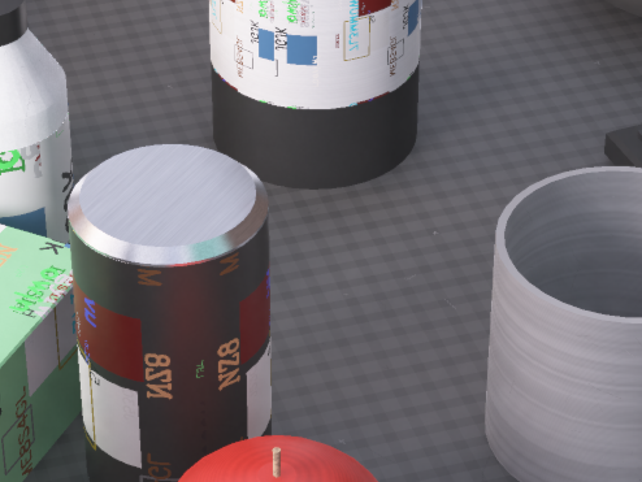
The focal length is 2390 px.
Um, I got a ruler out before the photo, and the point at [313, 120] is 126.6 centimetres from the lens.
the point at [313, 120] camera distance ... 126.6 centimetres
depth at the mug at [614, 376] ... 104.2 centimetres
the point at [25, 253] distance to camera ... 111.8 centimetres
